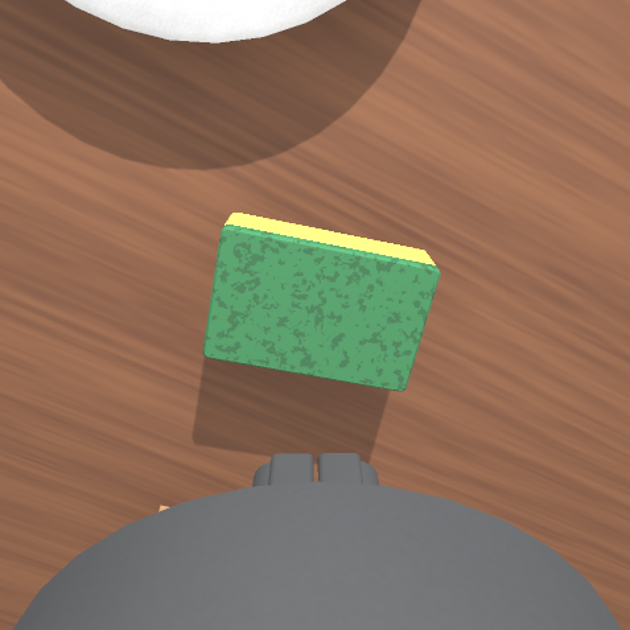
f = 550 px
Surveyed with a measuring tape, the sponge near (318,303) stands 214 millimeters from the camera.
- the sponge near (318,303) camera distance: 214 millimeters
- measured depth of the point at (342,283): 211 millimeters
